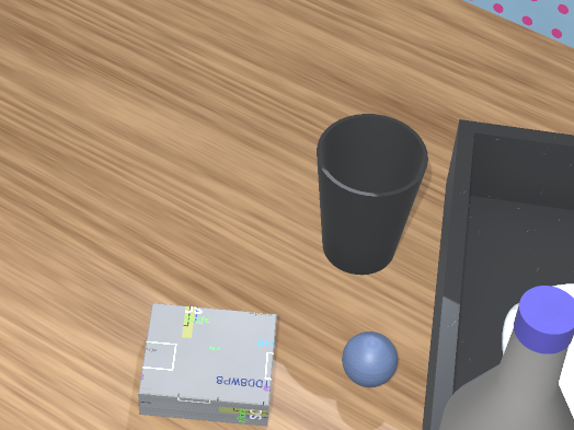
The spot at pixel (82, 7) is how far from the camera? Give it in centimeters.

130.2cm

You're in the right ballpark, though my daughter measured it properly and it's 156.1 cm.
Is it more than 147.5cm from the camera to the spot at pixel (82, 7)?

Yes

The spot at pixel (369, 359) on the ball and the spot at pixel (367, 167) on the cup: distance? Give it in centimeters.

19.5cm

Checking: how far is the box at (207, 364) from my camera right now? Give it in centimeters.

123.6cm

